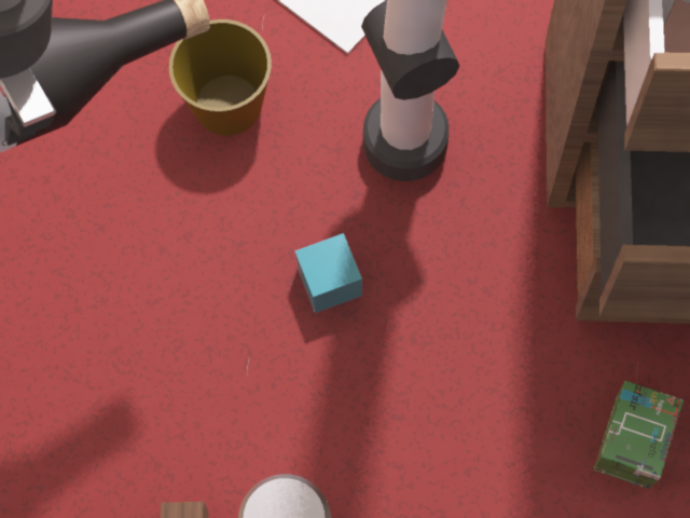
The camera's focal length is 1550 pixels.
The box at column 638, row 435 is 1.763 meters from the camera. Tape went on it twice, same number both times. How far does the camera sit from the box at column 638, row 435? 1.763 meters
